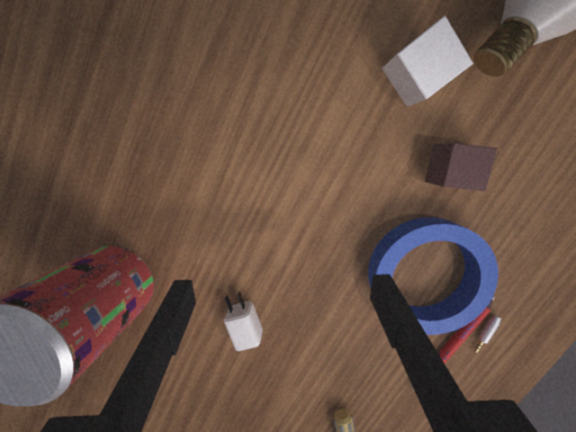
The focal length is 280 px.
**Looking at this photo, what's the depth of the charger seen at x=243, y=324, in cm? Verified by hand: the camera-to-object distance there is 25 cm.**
25

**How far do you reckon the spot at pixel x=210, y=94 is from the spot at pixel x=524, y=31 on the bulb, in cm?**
22.3

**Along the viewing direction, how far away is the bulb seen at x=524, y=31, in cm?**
18

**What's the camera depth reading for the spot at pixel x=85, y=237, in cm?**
26.4

